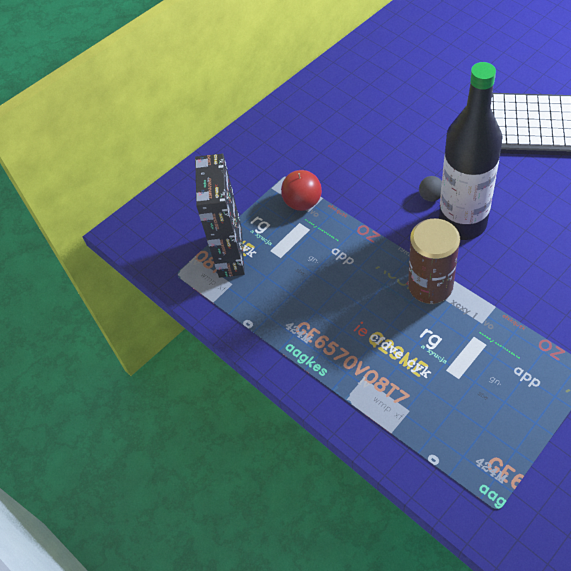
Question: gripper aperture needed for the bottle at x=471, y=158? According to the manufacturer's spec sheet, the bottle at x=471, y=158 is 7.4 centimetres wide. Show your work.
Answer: Physical size: about 7.4 cm (as stated)
Answer: 7.4 cm
